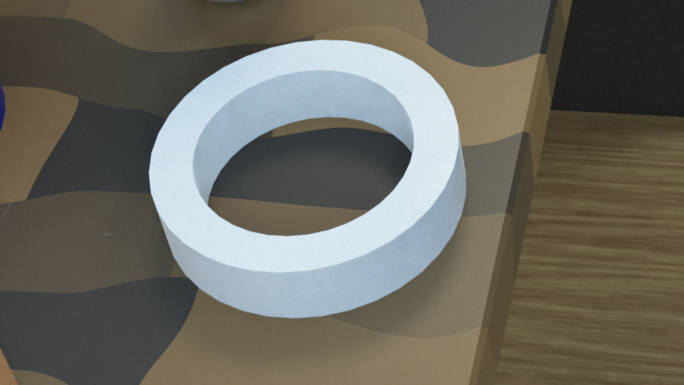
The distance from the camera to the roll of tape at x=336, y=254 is 59.5 cm.
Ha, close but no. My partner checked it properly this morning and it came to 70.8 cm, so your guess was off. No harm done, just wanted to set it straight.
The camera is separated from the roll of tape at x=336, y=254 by 70.8 cm.
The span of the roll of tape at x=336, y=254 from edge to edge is 12.4 cm.
